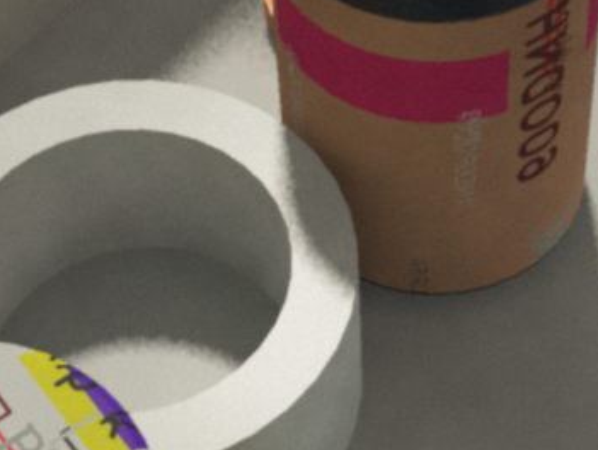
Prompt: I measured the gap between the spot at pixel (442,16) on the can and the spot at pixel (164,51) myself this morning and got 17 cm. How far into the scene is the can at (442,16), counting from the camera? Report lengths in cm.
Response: 53.3

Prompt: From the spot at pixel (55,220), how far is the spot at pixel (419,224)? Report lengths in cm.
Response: 10

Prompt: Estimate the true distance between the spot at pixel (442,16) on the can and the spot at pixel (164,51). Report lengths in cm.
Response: 17

